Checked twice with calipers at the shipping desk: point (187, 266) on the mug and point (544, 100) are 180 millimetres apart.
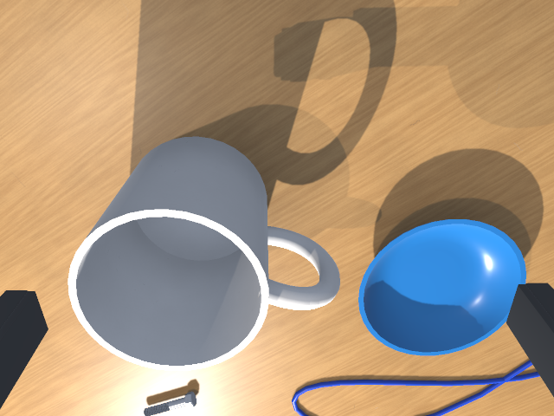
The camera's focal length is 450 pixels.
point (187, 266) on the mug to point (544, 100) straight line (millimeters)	180
